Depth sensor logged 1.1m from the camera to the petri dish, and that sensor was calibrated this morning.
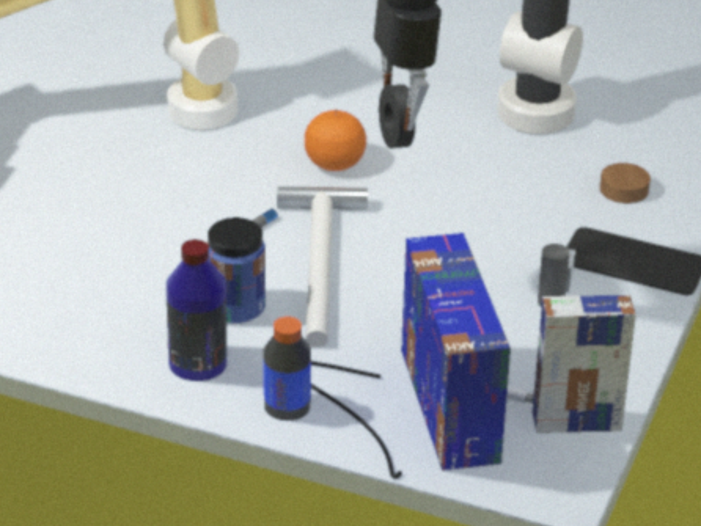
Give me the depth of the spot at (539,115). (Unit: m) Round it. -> 2.8m
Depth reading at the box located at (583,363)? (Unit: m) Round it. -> 2.3m
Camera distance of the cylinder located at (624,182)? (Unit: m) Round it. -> 2.7m
